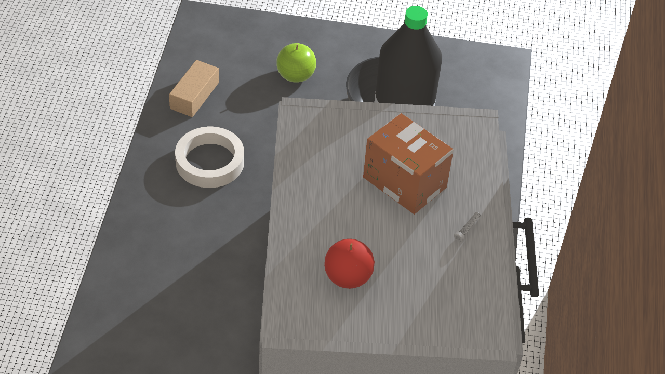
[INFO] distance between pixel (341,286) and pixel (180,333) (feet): 1
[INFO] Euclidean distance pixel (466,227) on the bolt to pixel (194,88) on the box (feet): 2
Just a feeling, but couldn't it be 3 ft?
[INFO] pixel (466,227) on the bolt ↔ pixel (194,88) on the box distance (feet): 2
